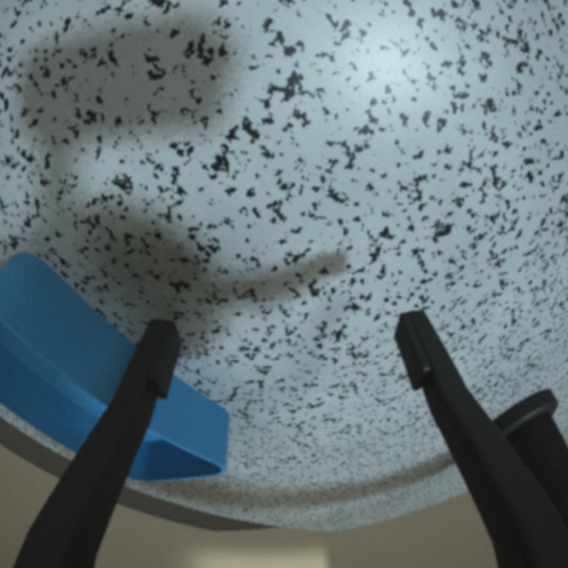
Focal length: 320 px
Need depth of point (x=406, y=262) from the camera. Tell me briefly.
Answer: About 12.2 centimetres.
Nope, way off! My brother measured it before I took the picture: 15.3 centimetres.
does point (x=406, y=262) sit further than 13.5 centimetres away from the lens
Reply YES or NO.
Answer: YES
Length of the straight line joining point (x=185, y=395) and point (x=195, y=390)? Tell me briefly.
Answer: It comes to 1.2 centimetres.
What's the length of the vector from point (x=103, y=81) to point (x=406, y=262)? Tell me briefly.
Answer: Straight line: 16.2 centimetres.
